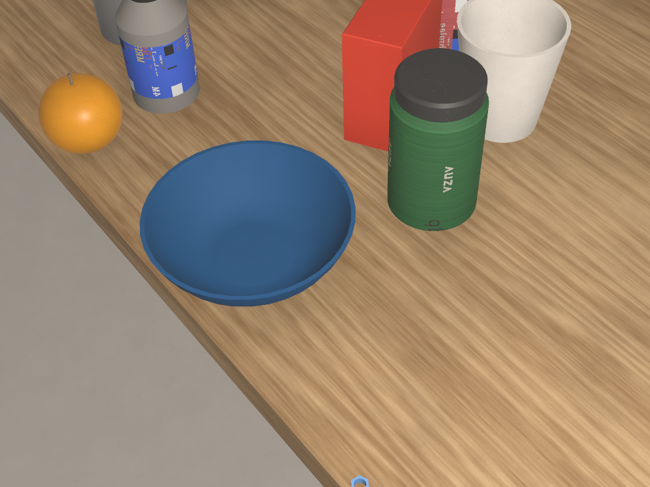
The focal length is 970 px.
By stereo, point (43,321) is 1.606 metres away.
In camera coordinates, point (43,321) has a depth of 1.606 metres.
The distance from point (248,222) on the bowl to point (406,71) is 0.157 metres.
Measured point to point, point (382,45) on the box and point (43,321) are 1.111 metres apart.
